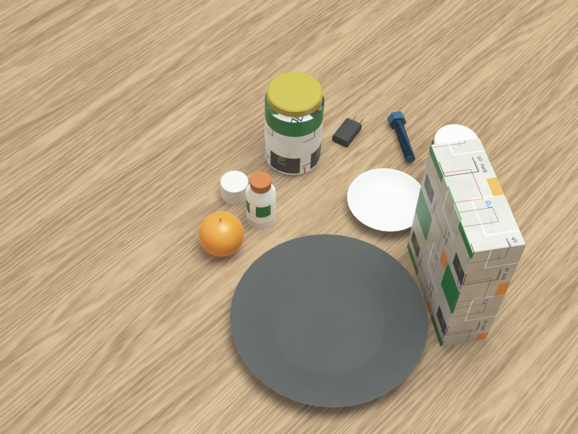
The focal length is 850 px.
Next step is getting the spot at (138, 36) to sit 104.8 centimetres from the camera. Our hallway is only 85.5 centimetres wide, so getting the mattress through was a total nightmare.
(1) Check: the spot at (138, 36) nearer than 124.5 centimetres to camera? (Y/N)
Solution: N
